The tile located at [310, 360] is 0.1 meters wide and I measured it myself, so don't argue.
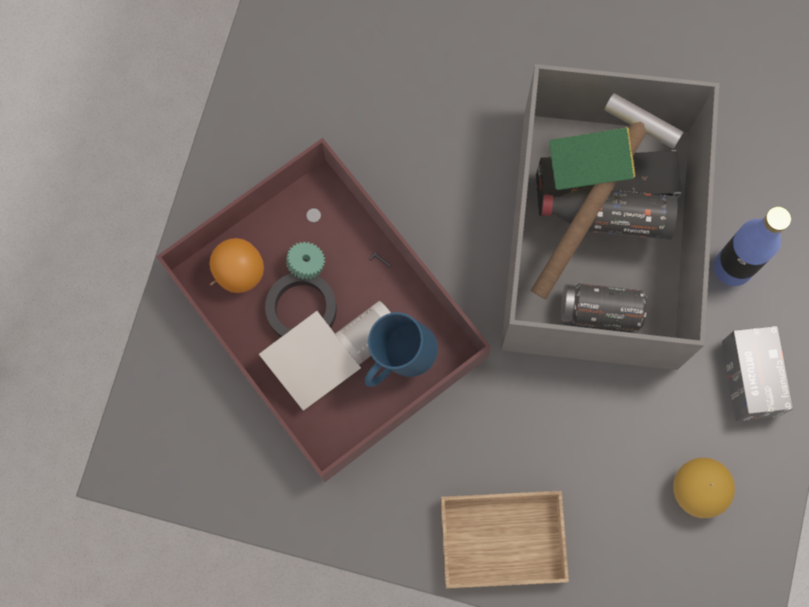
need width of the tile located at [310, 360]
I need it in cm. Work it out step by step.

Physical size = 10.0 cm (from the question)
No estimate is needed, so the answer is 10.0 cm.
